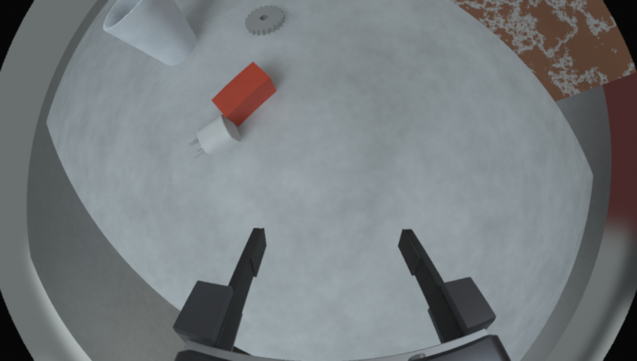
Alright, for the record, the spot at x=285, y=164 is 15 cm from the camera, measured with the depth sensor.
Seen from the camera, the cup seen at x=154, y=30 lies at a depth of 10 cm.
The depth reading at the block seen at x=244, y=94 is 13 cm.
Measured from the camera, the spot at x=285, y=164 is 15 cm away.
